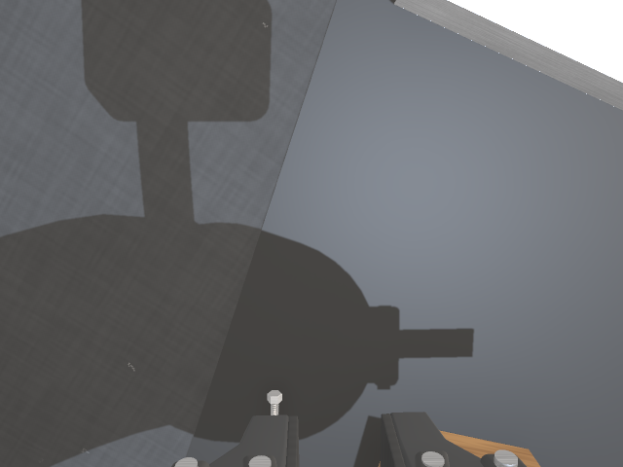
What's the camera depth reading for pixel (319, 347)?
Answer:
It's 6.7 inches away.
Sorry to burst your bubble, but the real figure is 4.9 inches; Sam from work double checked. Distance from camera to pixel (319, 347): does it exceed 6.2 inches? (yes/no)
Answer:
No.
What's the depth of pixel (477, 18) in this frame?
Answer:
That's 3.7 inches.
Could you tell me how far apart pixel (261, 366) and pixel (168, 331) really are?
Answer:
I get 1 inch.
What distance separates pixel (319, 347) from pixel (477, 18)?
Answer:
It comes to 3.3 inches.
